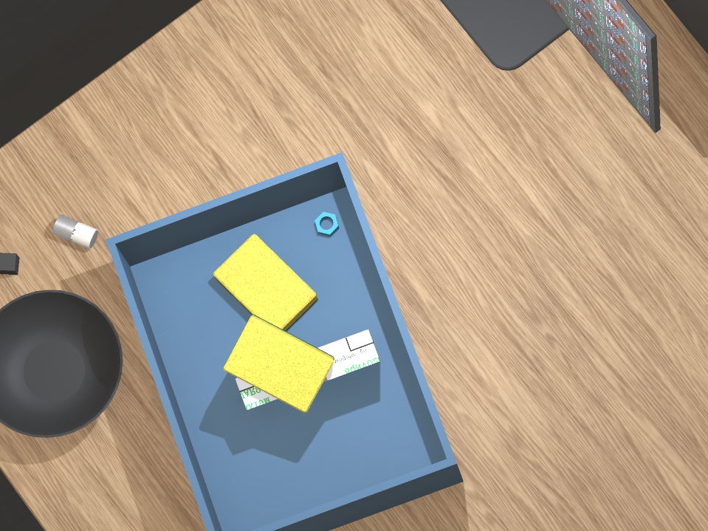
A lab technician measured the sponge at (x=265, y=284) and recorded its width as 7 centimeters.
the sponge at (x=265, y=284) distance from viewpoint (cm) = 423
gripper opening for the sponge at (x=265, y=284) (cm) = 7
